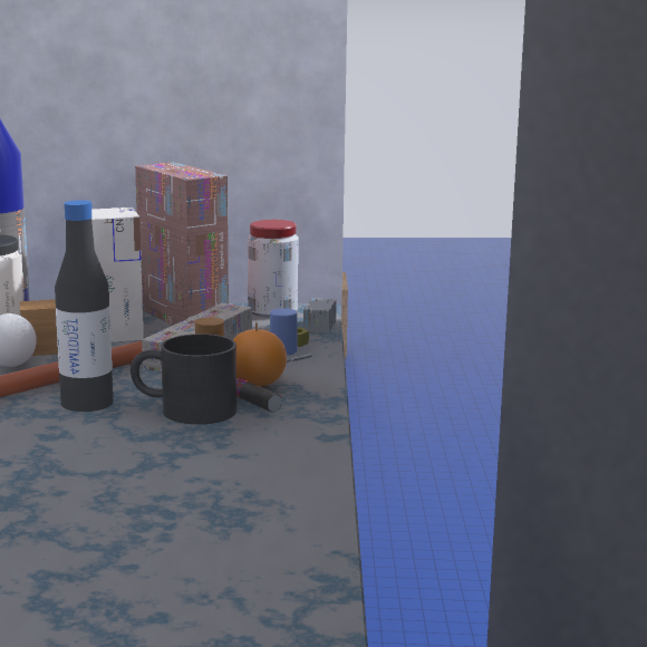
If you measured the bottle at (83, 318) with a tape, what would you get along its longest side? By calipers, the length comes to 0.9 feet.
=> 0.9 feet.
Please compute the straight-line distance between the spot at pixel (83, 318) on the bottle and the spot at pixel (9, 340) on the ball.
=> 0.7 feet
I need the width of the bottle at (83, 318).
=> 0.2 feet wide.
